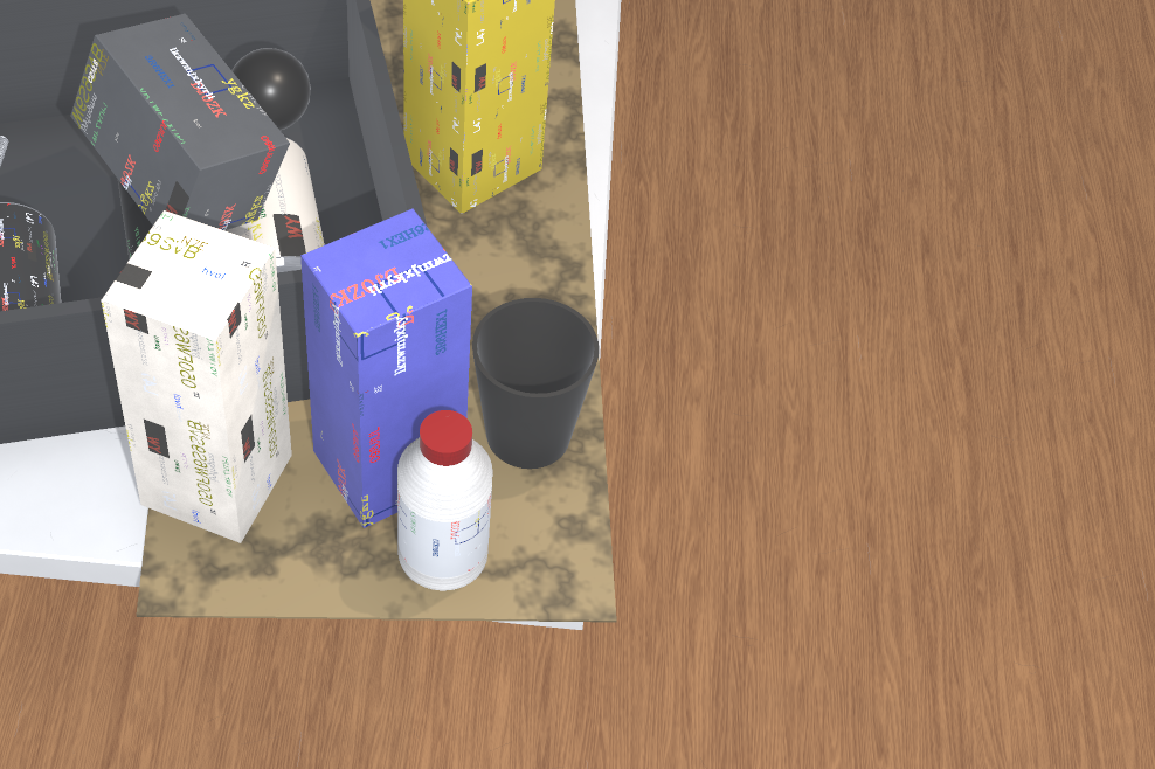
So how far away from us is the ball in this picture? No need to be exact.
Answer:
About 128 cm from the camera.
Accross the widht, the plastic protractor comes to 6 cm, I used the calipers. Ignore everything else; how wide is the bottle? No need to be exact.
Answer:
I'd estimate 5 cm.
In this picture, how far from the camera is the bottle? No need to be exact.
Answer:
About 110 cm from the camera.
